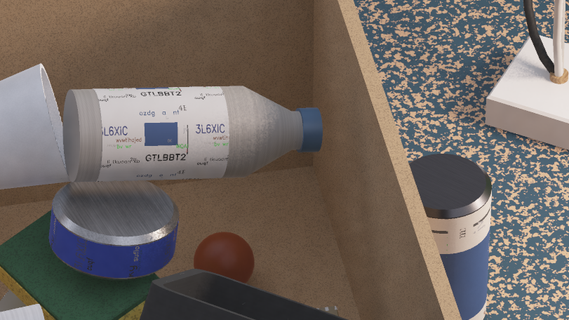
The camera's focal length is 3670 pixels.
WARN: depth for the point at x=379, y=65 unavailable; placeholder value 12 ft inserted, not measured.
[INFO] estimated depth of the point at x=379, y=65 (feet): 9.1
